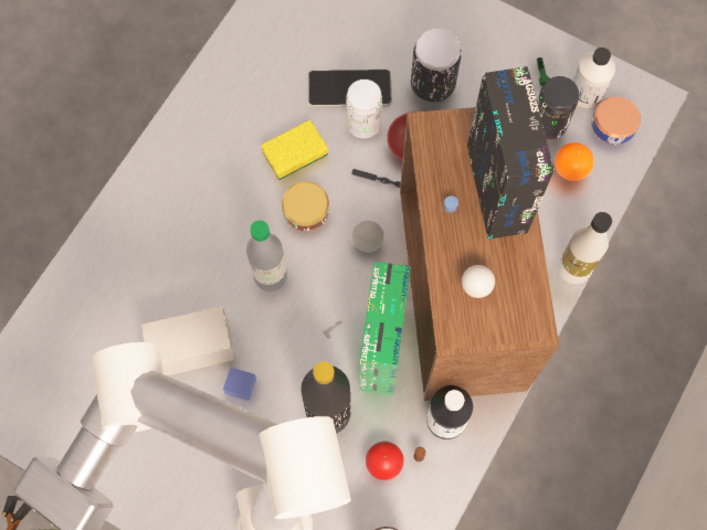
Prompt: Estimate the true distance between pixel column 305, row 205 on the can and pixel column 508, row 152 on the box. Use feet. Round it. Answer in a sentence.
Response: The direct distance between pixel column 305, row 205 on the can and pixel column 508, row 152 on the box works out to 2 feet.

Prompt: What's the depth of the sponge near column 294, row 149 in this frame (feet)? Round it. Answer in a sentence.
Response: The depth of the sponge near column 294, row 149 is 6 feet.

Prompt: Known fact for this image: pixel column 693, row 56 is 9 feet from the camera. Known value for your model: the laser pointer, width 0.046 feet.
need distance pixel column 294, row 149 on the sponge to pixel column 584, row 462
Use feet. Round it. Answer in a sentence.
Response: A straight line from pixel column 294, row 149 on the sponge to pixel column 584, row 462 would be 4 feet long.

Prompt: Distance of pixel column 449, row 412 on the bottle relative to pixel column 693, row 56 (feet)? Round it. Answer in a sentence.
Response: Pixel column 449, row 412 on the bottle and pixel column 693, row 56 are 5 feet apart.

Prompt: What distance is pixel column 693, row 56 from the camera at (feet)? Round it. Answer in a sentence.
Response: The distance between the lens and pixel column 693, row 56 is 9 feet.

